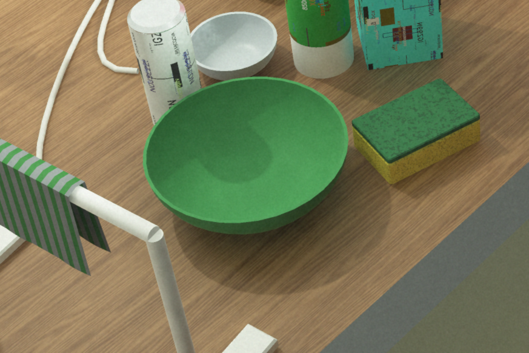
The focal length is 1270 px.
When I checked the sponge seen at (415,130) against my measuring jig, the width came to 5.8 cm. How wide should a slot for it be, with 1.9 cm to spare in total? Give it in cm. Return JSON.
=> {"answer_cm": 7.7}
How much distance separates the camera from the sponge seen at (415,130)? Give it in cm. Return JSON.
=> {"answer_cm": 94.2}
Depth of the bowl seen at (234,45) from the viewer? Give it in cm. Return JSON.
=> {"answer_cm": 108.4}
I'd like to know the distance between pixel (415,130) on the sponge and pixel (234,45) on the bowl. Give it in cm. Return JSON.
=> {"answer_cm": 20.7}
